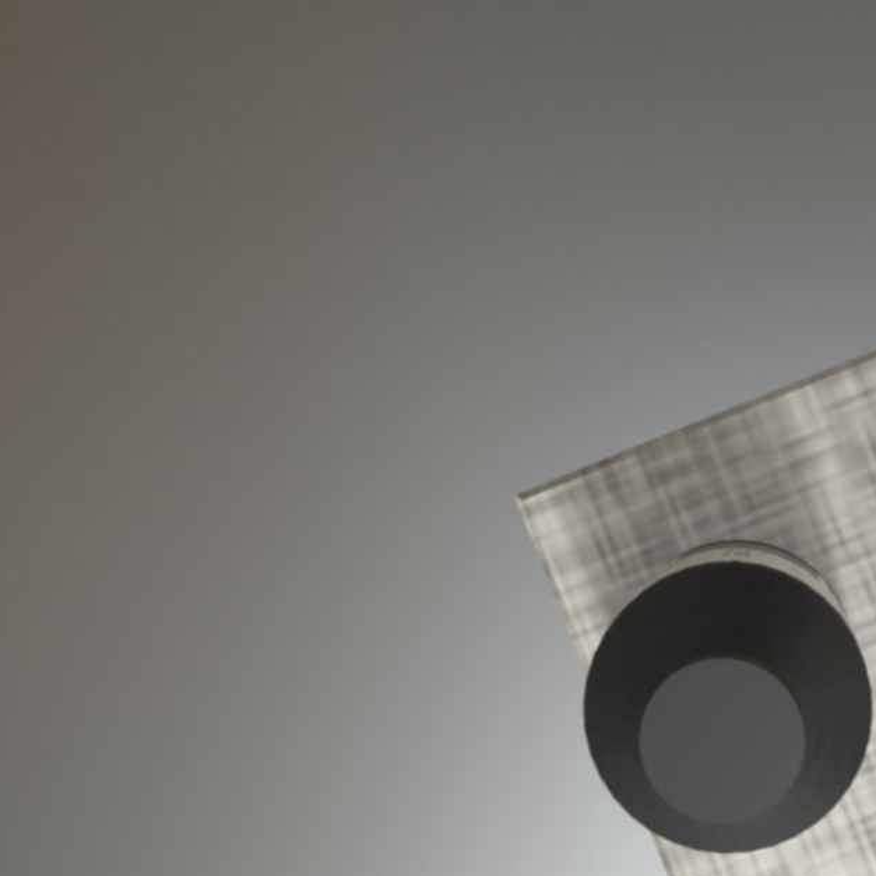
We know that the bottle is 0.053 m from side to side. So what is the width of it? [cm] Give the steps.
Real size = 5.3 cm (from the question)
Answer: 5.3 cm
